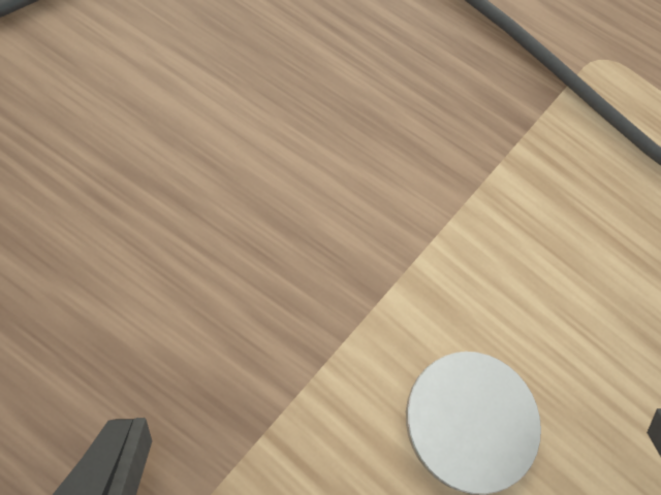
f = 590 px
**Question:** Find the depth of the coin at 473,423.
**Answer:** approximately 10.4 cm

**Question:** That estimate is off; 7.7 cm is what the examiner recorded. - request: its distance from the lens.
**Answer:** 7.7 cm

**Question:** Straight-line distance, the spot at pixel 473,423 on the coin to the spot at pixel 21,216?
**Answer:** approximately 6.8 cm

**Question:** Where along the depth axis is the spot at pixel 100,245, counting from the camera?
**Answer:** approximately 8.1 cm

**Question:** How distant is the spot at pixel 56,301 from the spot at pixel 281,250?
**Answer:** approximately 3.1 cm

